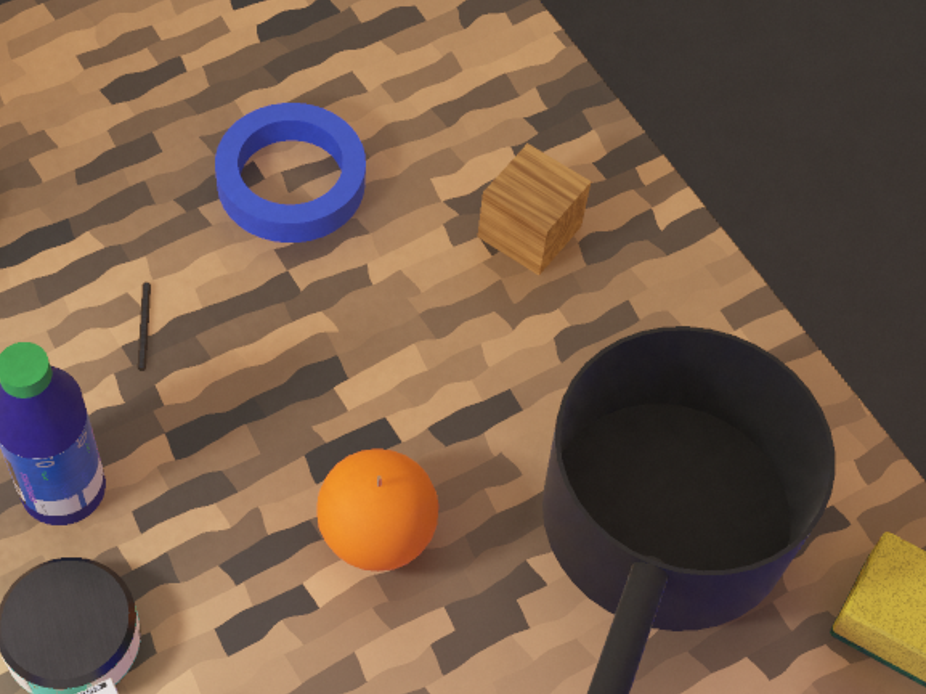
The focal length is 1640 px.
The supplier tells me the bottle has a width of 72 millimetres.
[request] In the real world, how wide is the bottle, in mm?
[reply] 72 millimetres.
